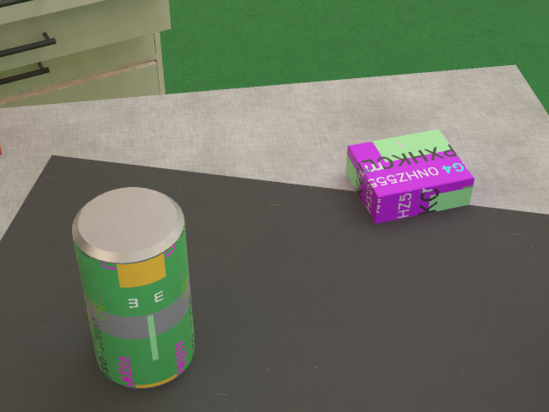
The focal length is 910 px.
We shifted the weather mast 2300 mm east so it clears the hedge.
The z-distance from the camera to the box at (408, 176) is 713 mm.
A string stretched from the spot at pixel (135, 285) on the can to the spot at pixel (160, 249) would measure 27 mm.
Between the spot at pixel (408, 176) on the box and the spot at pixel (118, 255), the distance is 283 mm.
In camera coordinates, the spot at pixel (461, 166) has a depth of 722 mm.
